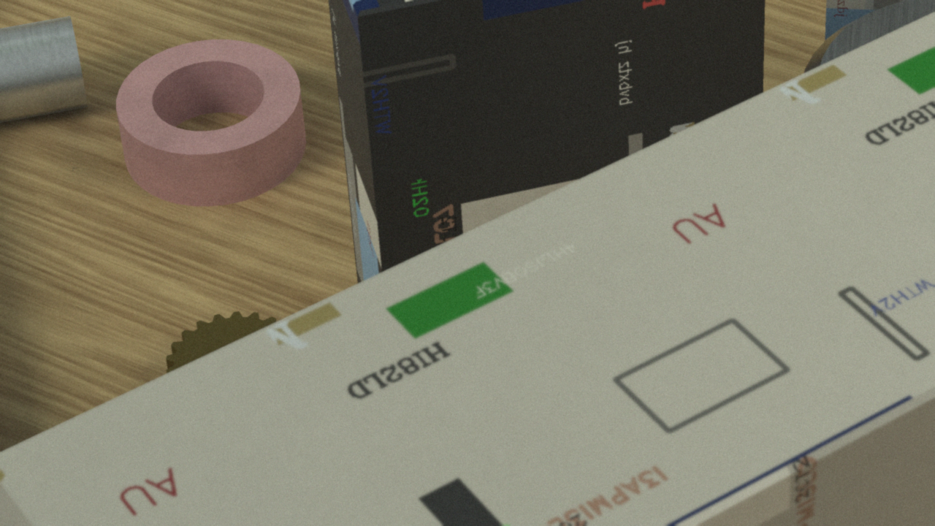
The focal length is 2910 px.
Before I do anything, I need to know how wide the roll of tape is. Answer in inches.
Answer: Roughly 2 in
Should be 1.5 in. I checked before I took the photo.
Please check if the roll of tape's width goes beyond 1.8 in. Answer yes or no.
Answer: No
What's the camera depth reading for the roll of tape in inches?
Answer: Roughly 23.5 in
